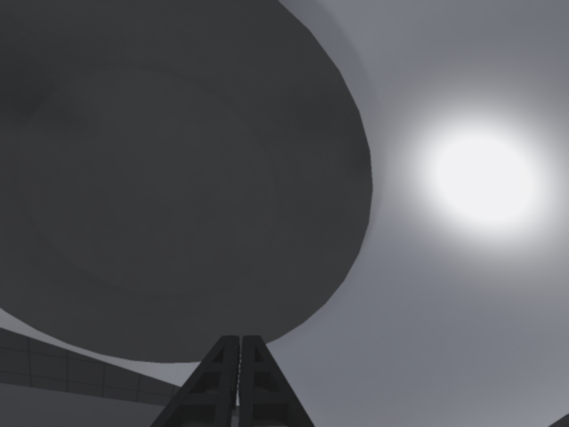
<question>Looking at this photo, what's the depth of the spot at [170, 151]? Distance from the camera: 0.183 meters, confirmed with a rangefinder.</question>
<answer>0.183 meters.</answer>
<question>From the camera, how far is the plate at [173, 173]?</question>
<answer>0.189 meters.</answer>
